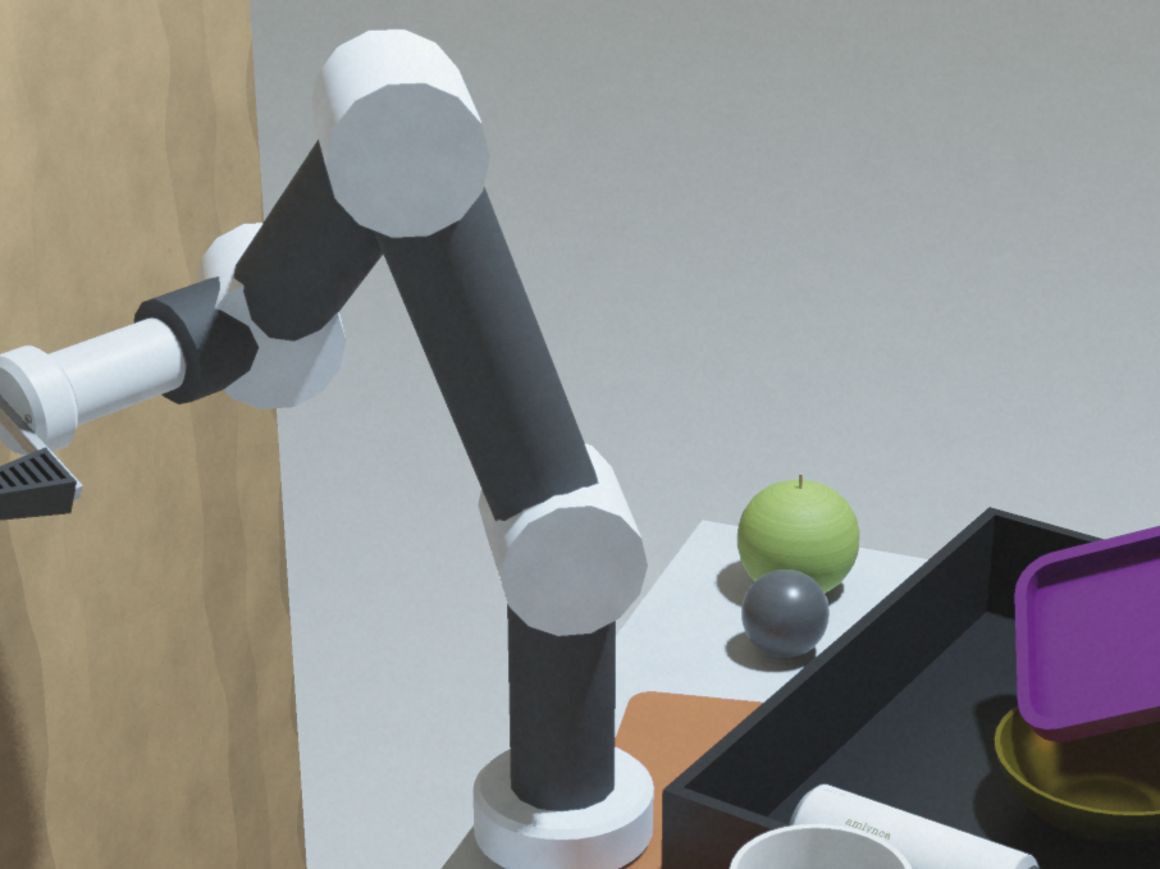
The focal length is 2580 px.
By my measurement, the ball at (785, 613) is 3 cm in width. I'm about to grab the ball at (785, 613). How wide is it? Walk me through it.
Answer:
Actual span ≈ 3.0 cm (your figure)
No estimate is needed, so the answer is 3.0 cm.
